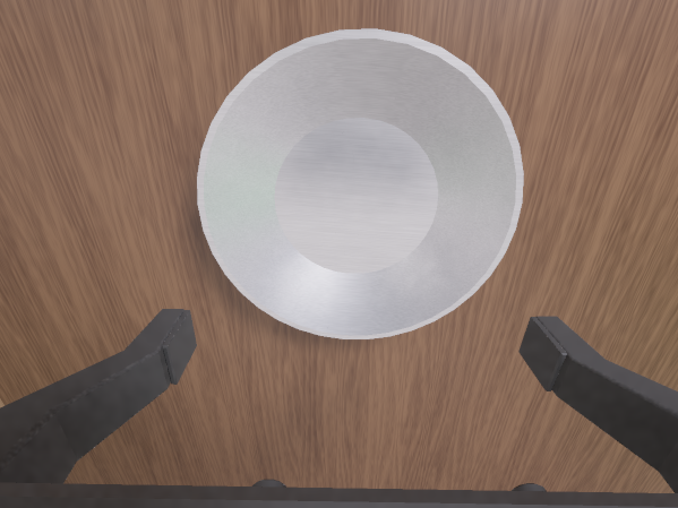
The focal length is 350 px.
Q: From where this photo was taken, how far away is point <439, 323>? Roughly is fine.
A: 22 cm.
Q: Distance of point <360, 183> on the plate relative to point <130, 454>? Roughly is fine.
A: 30 cm.
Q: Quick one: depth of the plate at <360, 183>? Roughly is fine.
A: 17 cm.
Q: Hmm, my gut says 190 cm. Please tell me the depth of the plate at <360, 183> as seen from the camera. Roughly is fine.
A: 17 cm.
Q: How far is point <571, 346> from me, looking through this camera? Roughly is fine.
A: 9 cm.
